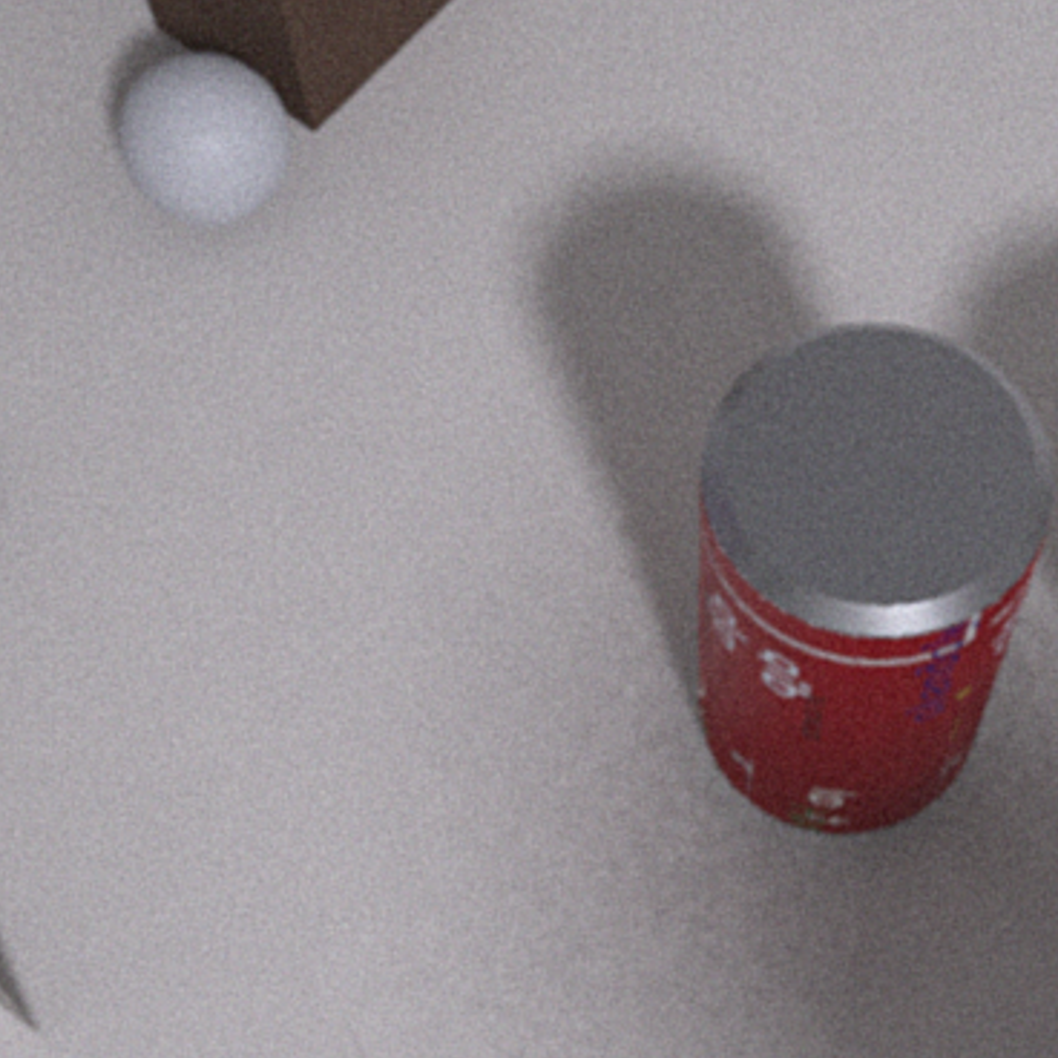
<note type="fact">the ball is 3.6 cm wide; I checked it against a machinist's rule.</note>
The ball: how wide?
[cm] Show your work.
Physical span ≈ 3.6 cm (as stated)
So the width is 3.6 cm.
